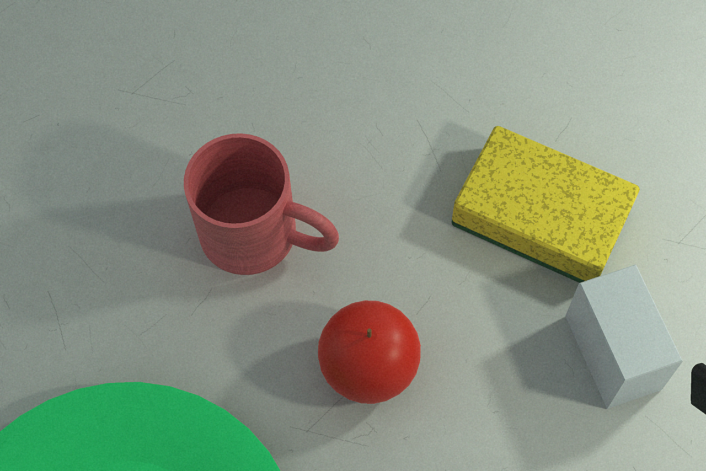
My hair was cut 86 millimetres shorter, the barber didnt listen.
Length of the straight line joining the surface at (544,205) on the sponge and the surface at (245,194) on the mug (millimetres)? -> 211 millimetres
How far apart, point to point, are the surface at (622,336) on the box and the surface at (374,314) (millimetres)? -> 156 millimetres
